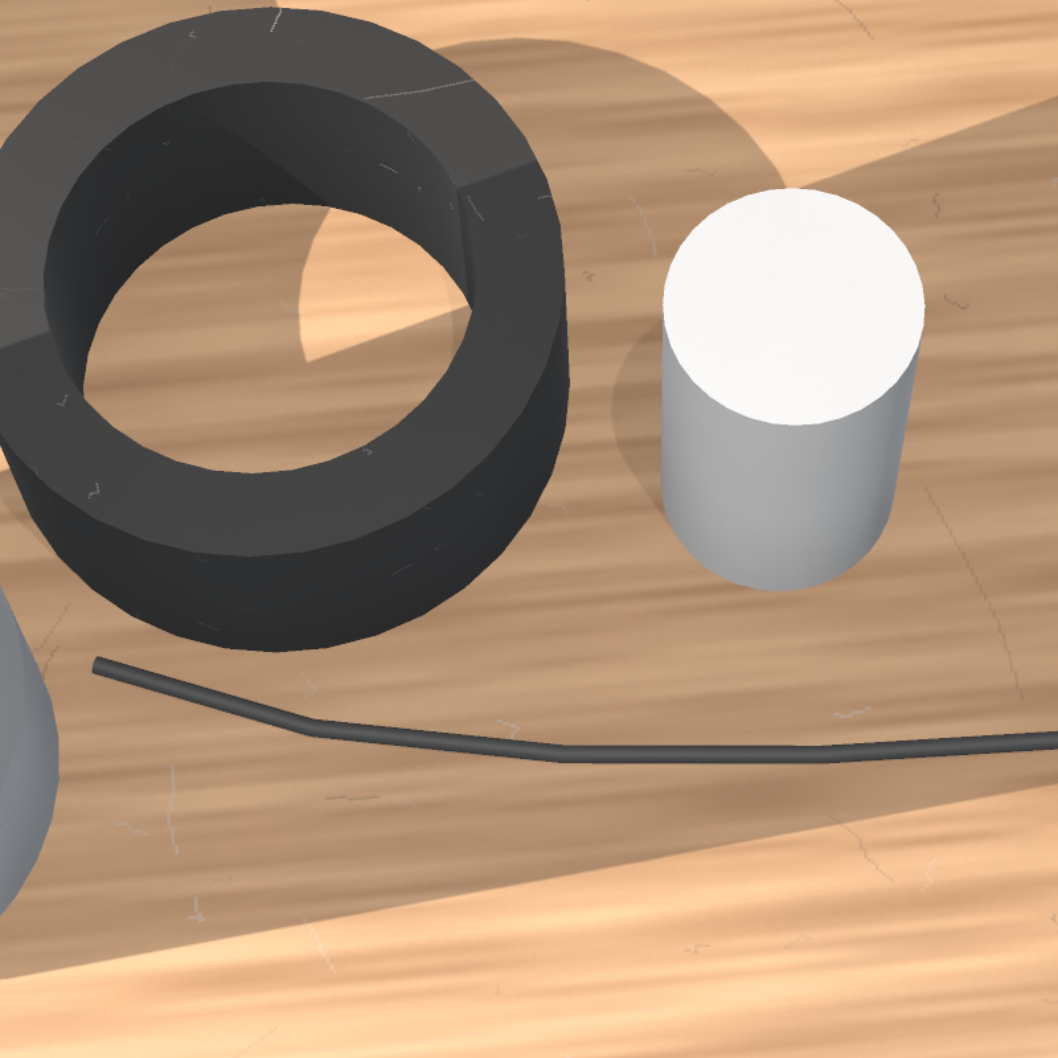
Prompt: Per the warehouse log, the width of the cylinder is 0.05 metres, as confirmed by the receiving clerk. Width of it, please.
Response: 0.05 metres

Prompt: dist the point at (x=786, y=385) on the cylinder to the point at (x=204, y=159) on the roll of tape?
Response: 0.16 metres

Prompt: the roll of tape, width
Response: 0.12 metres

